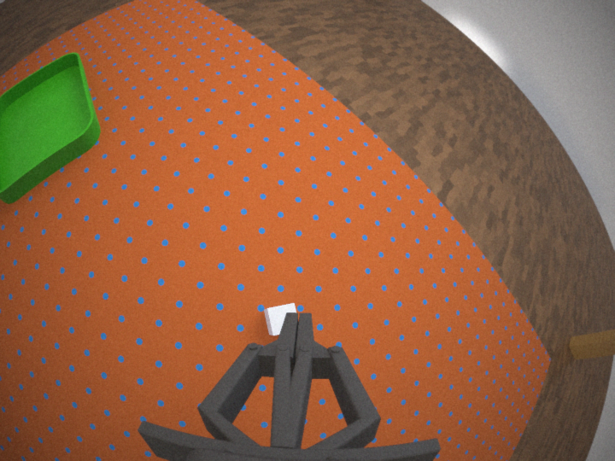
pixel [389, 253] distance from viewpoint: 0.316 m
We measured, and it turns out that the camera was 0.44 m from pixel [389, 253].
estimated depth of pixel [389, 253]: 0.44 m
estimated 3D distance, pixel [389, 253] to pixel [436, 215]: 0.151 m
